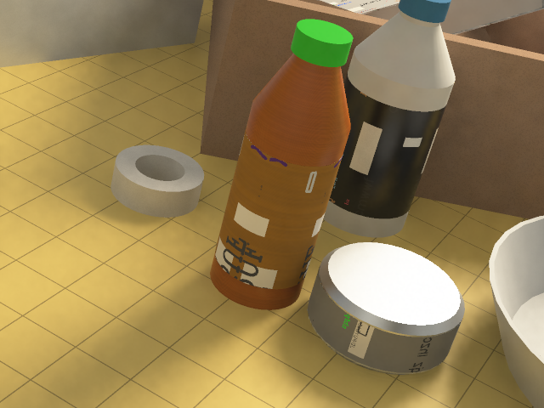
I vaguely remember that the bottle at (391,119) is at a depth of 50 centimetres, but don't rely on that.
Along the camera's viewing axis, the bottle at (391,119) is 66.2 centimetres out.
